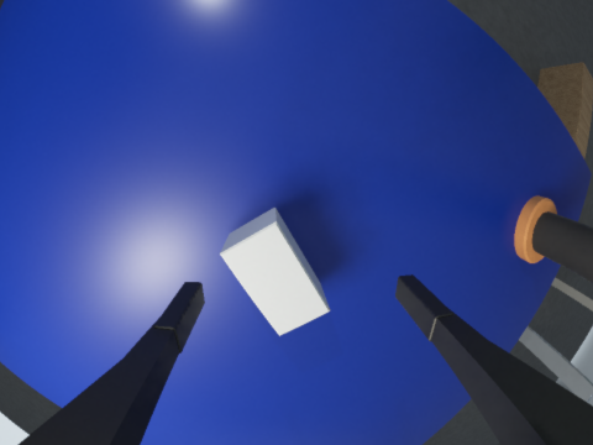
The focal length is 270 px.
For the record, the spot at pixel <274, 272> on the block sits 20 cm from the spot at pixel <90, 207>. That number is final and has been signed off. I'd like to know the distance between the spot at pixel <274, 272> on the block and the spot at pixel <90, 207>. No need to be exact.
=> It's 20 cm.
